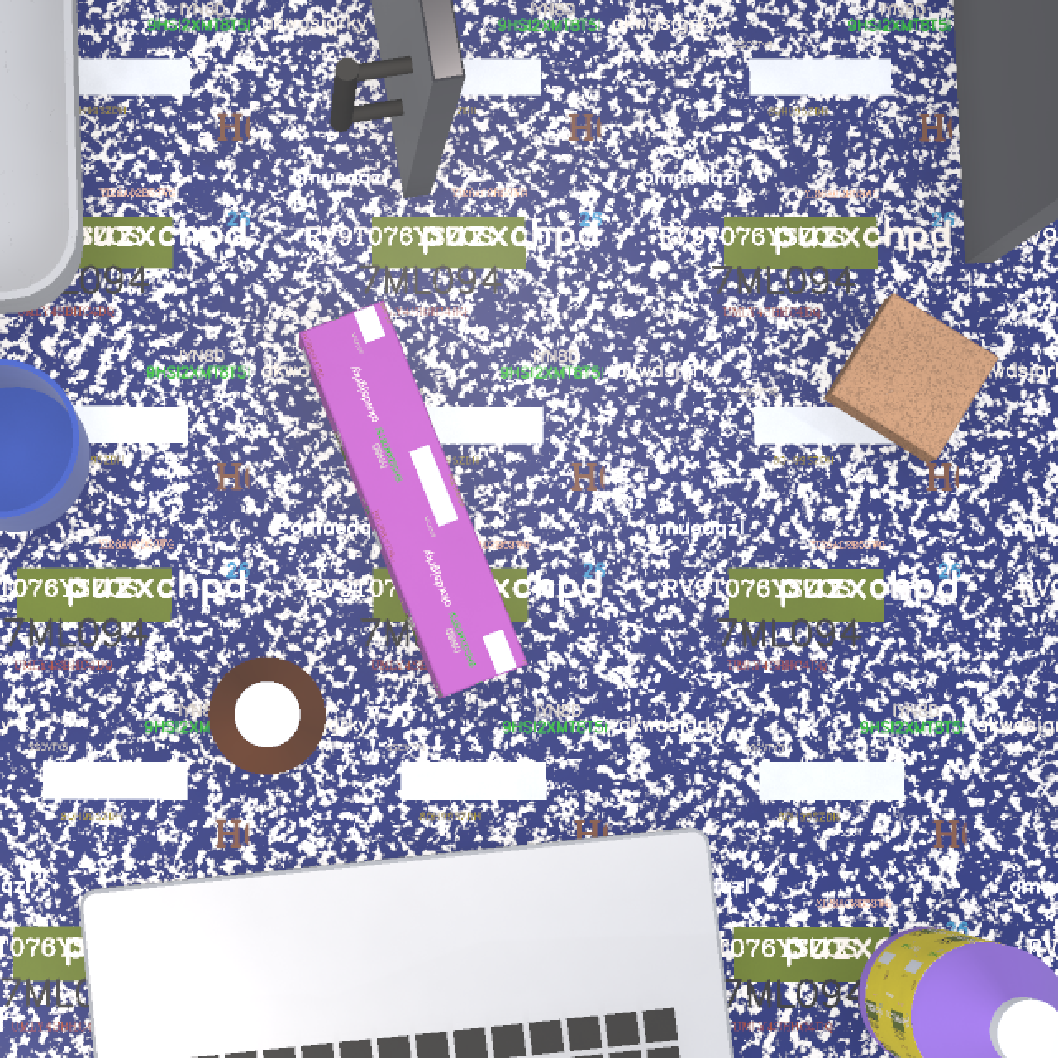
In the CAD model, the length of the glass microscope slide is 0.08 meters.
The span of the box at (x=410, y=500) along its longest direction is 0.19 meters.
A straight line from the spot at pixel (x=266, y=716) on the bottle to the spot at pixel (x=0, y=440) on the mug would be 0.24 meters long.
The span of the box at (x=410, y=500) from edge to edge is 0.05 meters.
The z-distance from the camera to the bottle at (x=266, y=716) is 1.24 meters.
